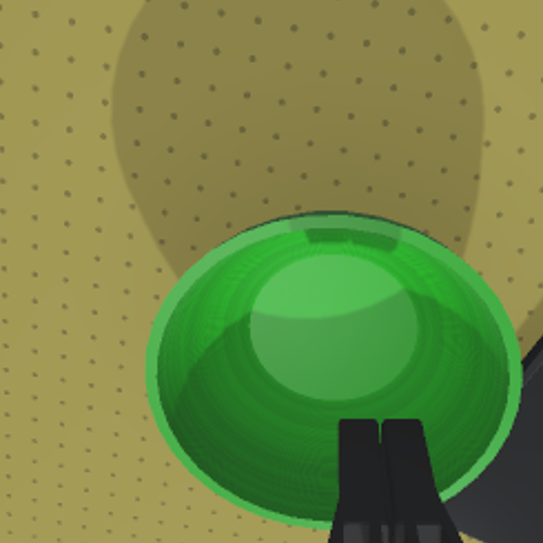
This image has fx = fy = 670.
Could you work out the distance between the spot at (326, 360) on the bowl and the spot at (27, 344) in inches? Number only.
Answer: 3.6
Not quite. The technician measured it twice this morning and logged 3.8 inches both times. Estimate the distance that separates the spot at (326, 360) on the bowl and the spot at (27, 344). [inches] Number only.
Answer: 3.8
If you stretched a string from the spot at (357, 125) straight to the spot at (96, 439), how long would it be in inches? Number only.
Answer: 5.5
